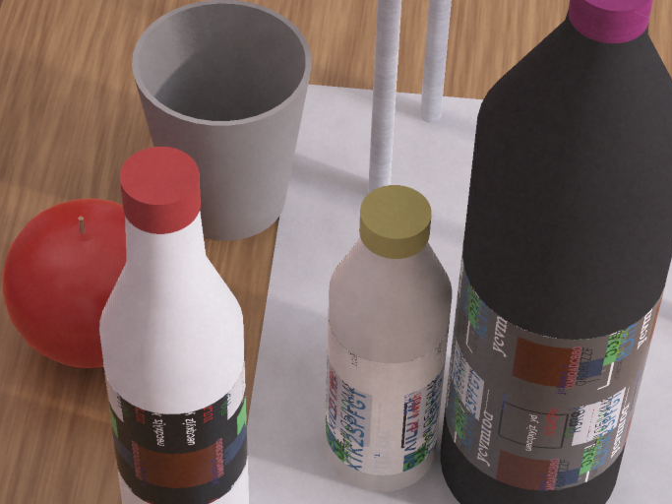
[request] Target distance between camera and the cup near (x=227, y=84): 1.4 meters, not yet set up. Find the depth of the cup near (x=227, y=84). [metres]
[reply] about 1.005 meters
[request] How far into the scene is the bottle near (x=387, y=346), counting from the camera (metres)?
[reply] about 0.812 meters
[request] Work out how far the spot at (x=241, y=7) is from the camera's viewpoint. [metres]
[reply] about 0.97 meters
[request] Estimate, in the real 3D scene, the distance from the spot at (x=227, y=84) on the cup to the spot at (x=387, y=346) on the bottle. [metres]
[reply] about 0.245 meters
